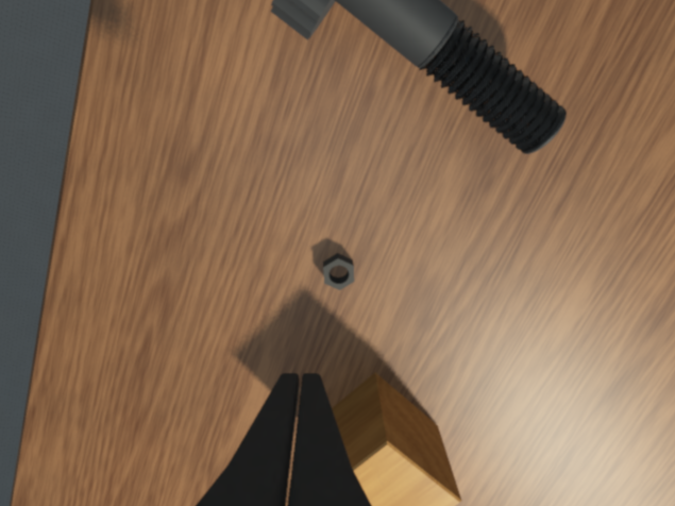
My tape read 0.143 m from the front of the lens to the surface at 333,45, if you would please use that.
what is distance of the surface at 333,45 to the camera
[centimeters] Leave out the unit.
14.3
